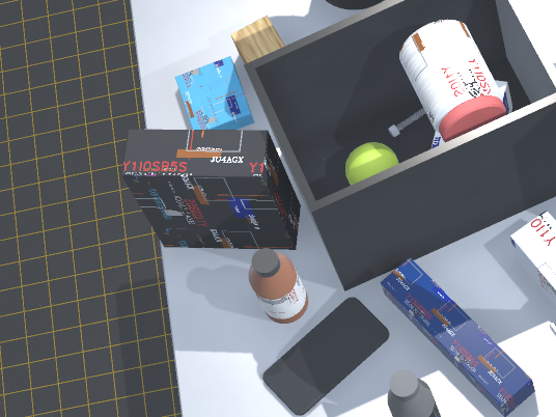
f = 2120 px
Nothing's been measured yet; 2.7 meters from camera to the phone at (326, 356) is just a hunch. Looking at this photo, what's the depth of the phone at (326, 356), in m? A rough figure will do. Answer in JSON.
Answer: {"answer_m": 2.4}
